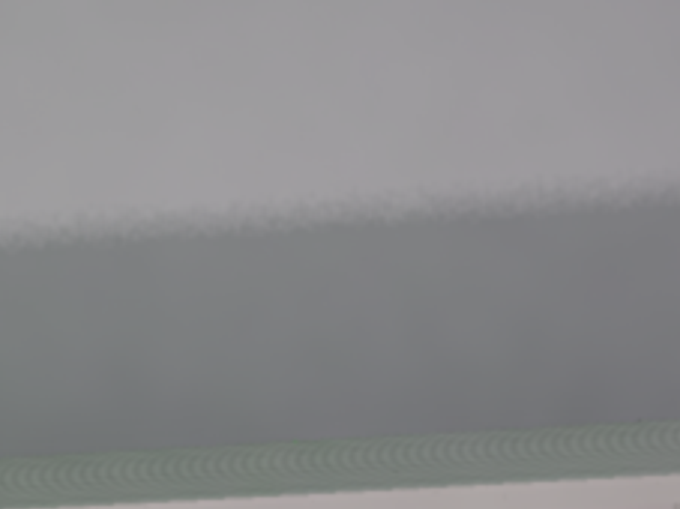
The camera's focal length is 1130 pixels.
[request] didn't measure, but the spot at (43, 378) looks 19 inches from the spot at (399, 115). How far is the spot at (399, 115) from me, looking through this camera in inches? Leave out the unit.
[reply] 10.6
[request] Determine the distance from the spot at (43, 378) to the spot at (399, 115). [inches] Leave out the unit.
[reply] 4.2
